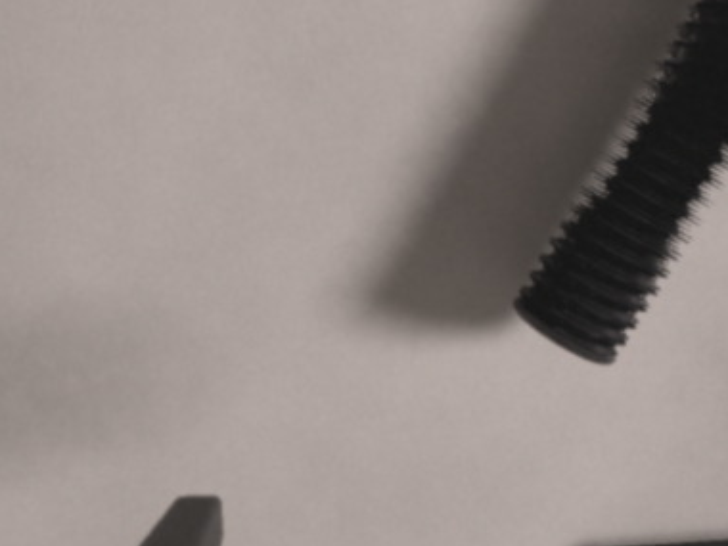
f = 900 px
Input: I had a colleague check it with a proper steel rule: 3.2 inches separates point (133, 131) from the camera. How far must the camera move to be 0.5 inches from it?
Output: 2.7 inches.
